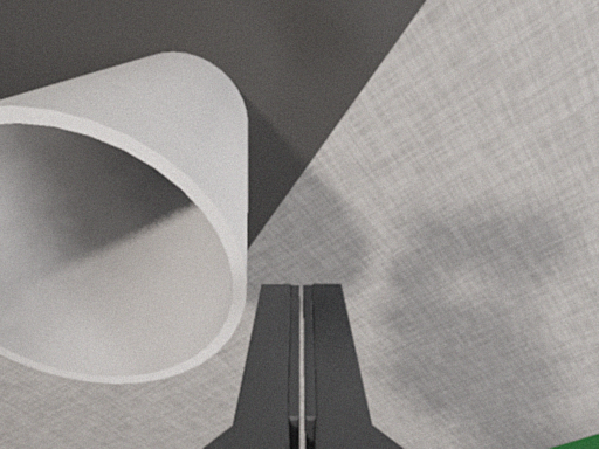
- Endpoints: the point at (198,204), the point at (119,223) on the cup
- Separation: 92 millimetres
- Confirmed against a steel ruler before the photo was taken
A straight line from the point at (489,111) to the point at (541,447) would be 296 millimetres long.
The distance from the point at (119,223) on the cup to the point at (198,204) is 92 millimetres.
